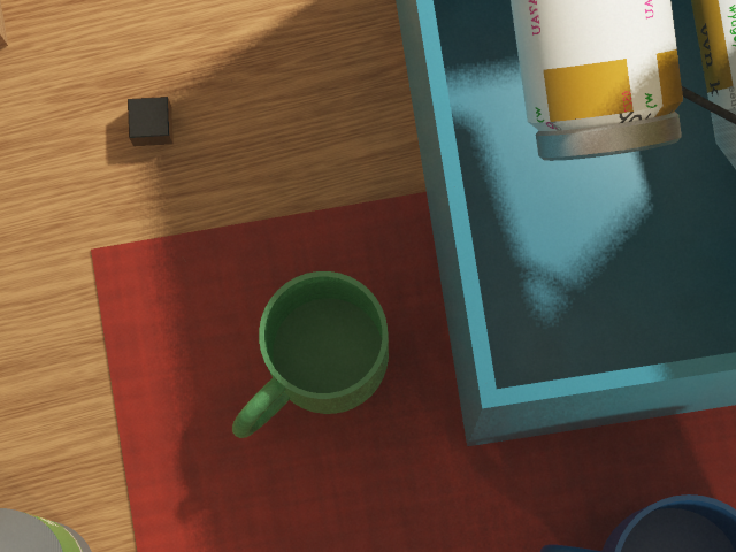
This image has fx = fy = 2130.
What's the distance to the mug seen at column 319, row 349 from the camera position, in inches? The mug seen at column 319, row 349 is at a depth of 48.5 in.
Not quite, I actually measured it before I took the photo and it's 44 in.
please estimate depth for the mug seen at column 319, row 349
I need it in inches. Measured from the camera, the mug seen at column 319, row 349 is 44 in away.
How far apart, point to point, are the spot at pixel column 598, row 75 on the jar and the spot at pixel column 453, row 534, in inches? Between the spot at pixel column 598, row 75 on the jar and the spot at pixel column 453, row 534, the distance is 11.1 in.
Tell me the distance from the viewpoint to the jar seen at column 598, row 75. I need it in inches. Seen from the camera, the jar seen at column 598, row 75 lies at a depth of 37 in.
